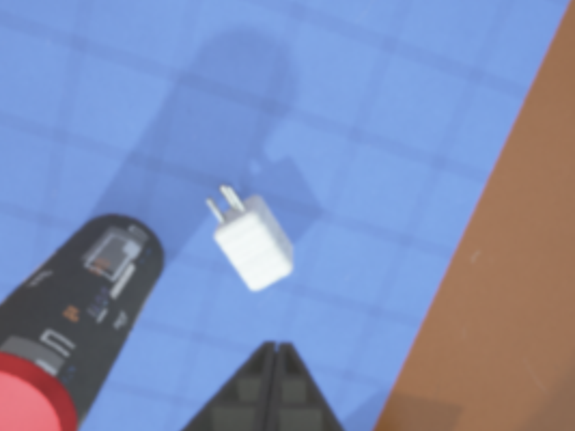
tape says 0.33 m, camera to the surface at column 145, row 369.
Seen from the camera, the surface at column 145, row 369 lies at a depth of 0.33 m.
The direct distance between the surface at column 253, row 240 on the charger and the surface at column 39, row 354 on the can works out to 0.114 m.
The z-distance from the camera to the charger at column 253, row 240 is 0.261 m.
